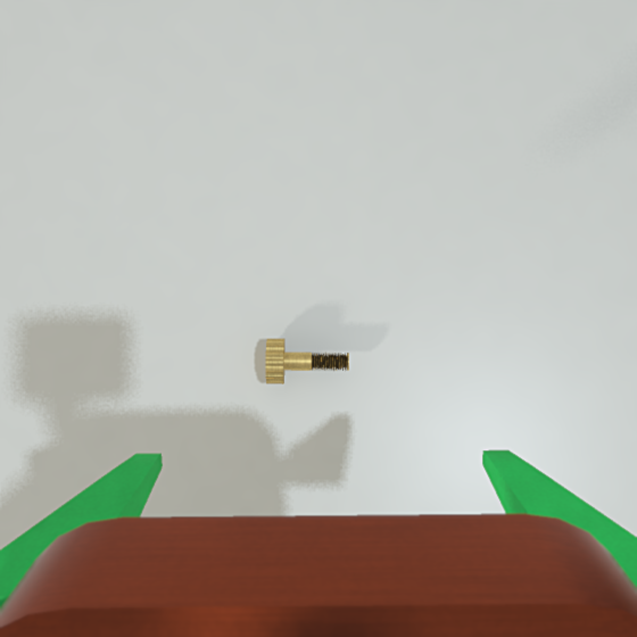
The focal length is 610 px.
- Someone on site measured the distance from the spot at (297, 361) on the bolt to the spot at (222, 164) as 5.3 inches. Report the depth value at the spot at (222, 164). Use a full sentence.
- The range from the camera to the spot at (222, 164) is 15 inches.
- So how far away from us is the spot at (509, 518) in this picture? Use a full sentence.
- In camera coordinates, the spot at (509, 518) has a depth of 4.3 inches.
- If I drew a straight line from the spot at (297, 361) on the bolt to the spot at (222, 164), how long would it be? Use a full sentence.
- The Euclidean distance from the spot at (297, 361) on the bolt to the spot at (222, 164) measures 5.3 inches.
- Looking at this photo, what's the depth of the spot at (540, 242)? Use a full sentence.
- The spot at (540, 242) sits 14.9 inches from the camera.
